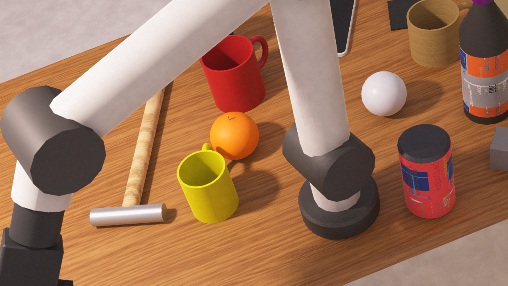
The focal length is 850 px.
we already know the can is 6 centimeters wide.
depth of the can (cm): 100
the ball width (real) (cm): 6
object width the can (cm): 6
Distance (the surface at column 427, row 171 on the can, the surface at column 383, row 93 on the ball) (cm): 19
